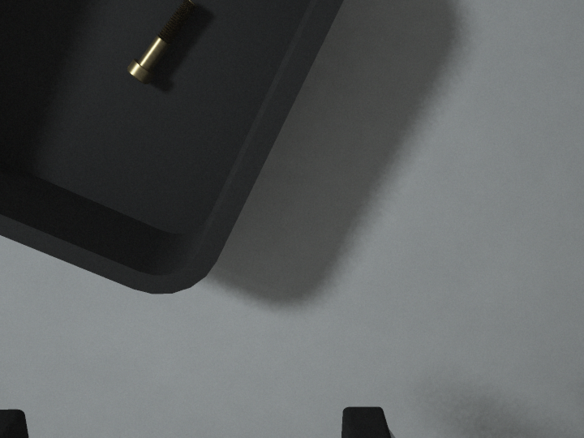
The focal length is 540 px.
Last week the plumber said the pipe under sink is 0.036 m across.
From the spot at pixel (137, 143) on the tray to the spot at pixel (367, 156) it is 0.093 m.
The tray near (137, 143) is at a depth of 0.213 m.
